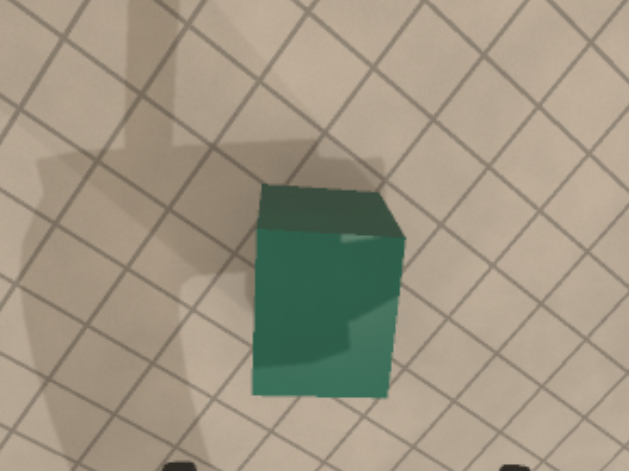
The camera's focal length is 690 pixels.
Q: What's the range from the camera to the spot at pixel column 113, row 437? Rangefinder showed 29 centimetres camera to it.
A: In camera coordinates, the spot at pixel column 113, row 437 has a depth of 29 centimetres.
